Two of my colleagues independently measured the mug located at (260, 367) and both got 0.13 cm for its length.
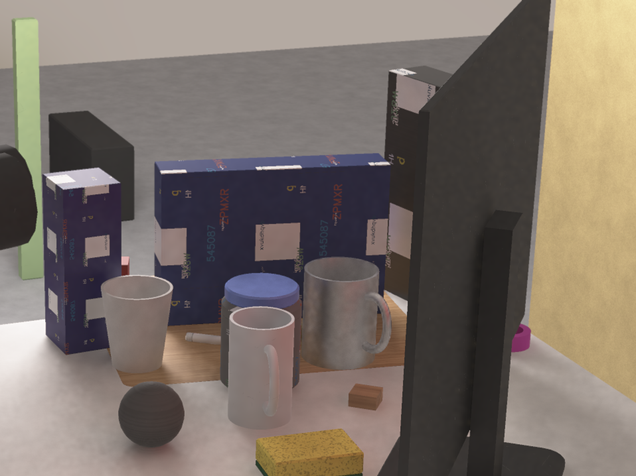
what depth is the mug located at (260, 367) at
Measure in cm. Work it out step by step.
0.13 cm can't be right, so I'll go by the picture.
Actual size ≈ 13.0 cm
Edges: (258, 429), (262, 306)
Apparent size = √((262 - 258)² + (429 - 306)²) = 123 px
Focal length ≈ 1720 px
Depth = focal length · actual size / apparent size = 1720 · 13.0 / 123 = 181.8 cm
